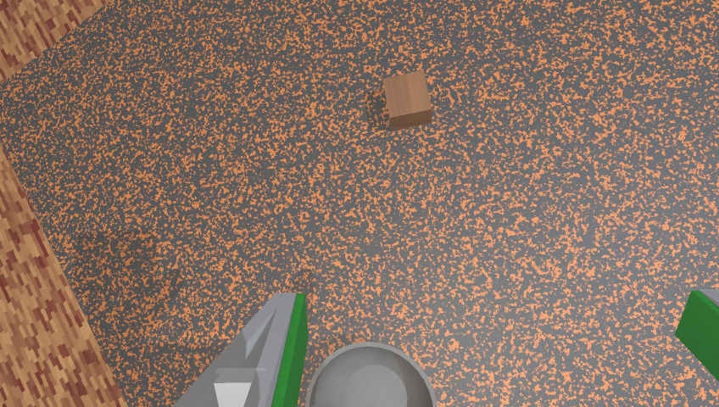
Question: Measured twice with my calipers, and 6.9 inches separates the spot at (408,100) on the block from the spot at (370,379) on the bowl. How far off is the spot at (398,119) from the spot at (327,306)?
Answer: 5.1 inches.

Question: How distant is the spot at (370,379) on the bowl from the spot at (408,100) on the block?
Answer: 6.9 inches.

